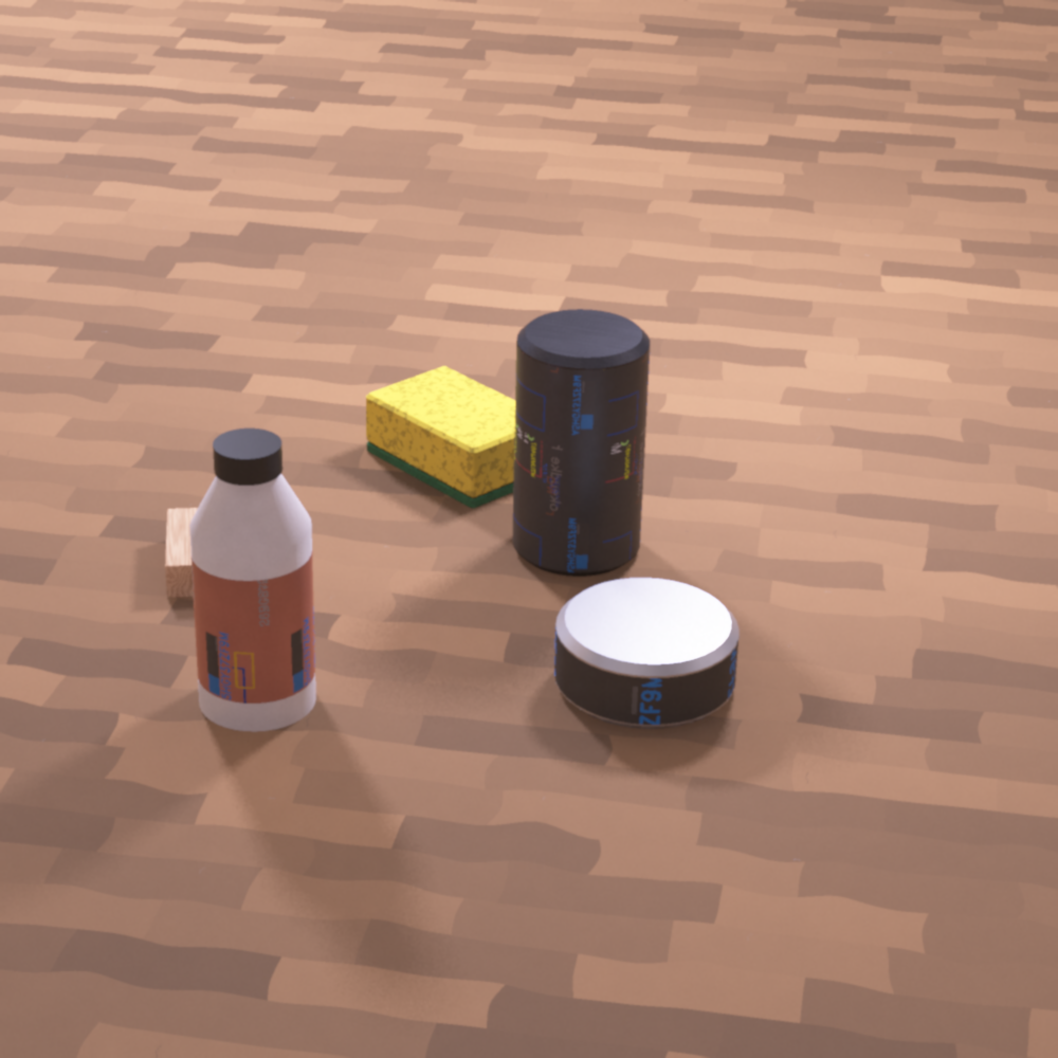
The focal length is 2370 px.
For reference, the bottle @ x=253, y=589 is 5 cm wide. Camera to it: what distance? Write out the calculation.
True span ≈ 5.0 cm (from the question)
Opposite edges: (192, 581), (313, 577)
Span in pixels = sqrt((313 - 192)^2 + (581 - 577)^2) = 121 px
Depth = focal length * true span / span in pixels = 2370 * 5.0 / 121 = 97.9 cm
